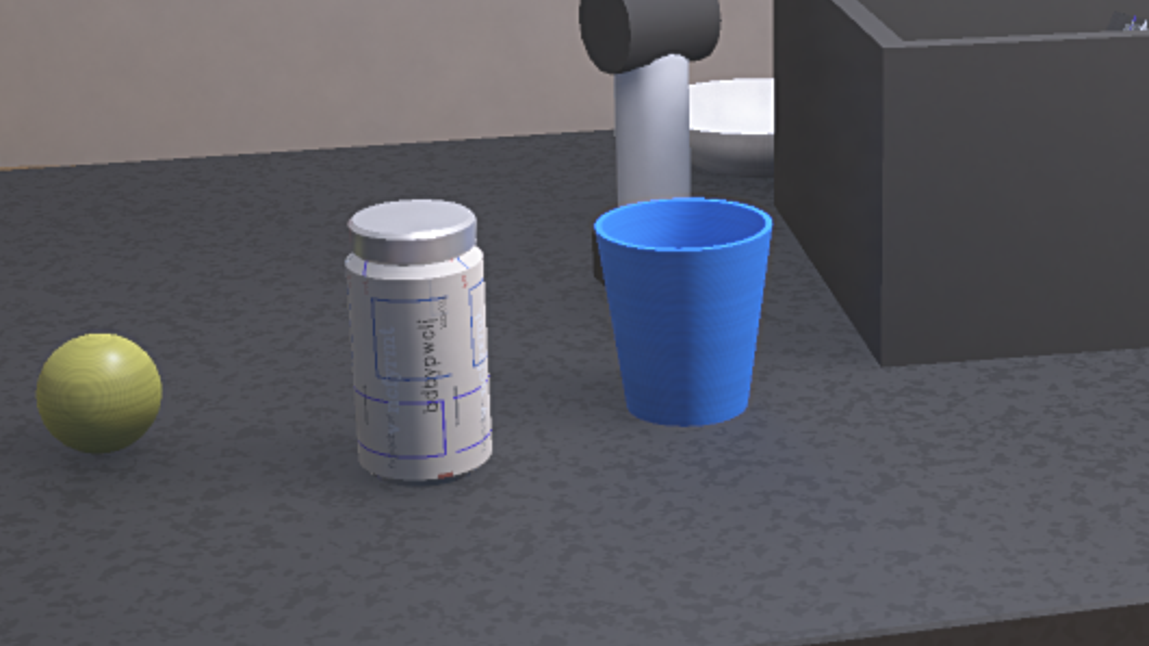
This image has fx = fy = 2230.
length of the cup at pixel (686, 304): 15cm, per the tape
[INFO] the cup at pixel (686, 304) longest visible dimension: 15cm
